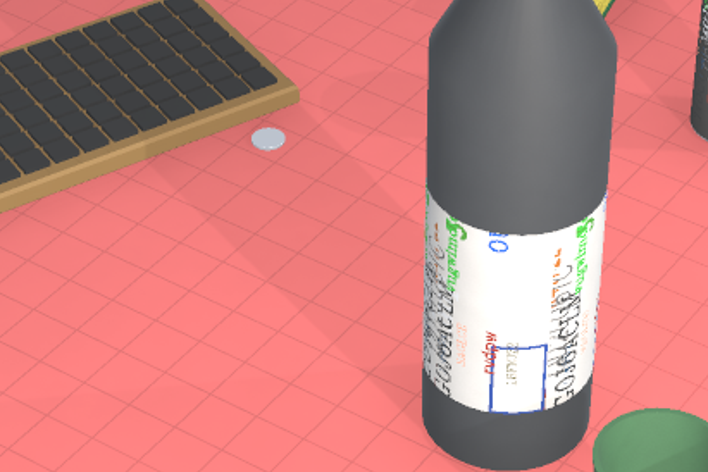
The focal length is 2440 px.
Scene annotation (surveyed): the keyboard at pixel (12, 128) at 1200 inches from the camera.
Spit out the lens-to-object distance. That 1200 inches doesn't fit this picture. I'd estimate 56.7 inches.
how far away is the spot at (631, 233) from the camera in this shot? 54.7 inches
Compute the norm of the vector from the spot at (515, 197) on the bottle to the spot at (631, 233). 10.8 inches
